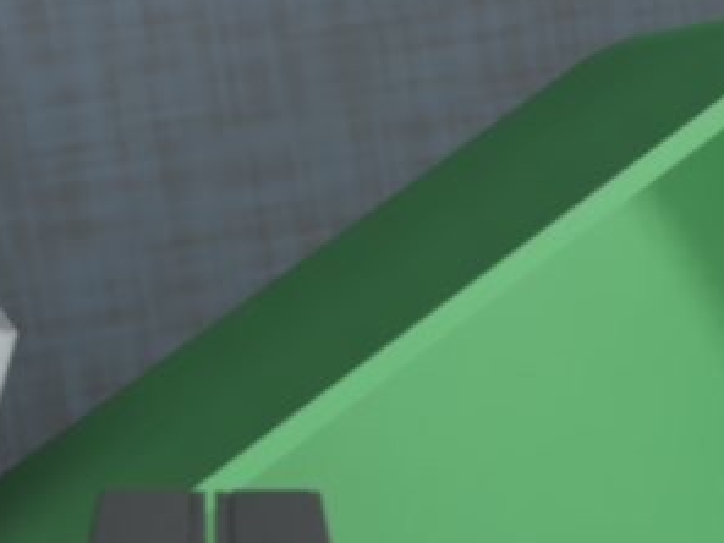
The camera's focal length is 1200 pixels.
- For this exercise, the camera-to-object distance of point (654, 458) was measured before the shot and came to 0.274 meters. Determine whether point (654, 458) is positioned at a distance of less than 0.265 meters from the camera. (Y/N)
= N
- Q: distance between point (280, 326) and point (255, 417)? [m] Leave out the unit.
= 0.036
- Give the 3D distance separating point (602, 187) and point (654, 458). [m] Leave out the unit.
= 0.109
